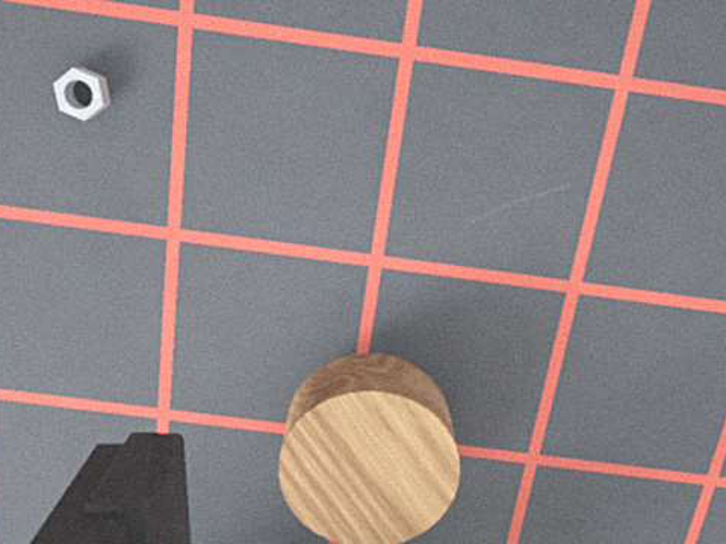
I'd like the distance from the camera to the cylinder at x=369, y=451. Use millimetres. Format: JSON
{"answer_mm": 166}

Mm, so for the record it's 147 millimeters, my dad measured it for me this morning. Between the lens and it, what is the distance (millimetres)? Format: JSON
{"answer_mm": 147}

